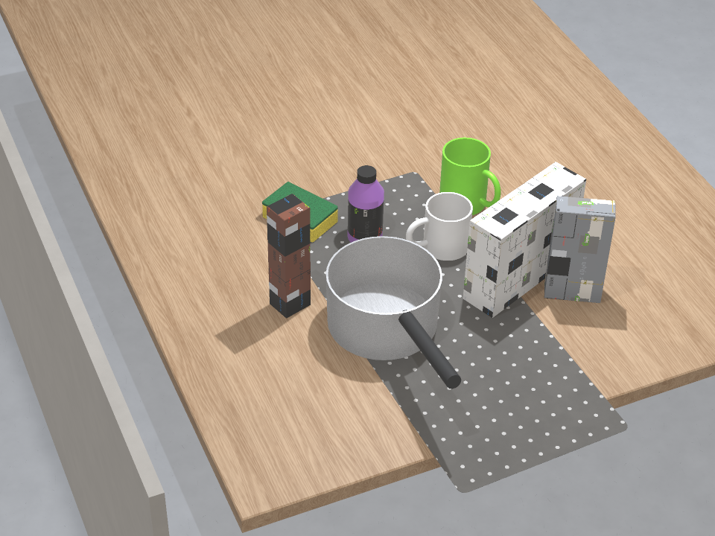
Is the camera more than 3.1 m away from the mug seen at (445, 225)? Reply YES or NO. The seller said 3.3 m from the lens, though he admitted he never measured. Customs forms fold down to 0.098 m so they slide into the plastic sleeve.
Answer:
NO.
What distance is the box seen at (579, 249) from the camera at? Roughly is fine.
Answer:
2.2 m.
